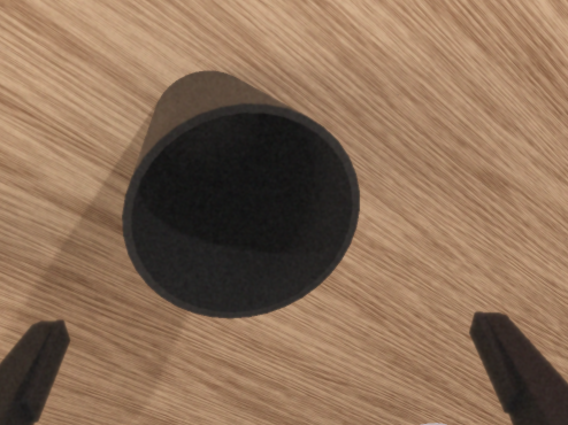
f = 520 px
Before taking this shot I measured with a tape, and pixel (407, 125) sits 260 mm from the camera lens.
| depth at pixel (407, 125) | 260 mm |
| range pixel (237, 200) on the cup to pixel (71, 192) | 76 mm |
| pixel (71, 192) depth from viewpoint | 233 mm |
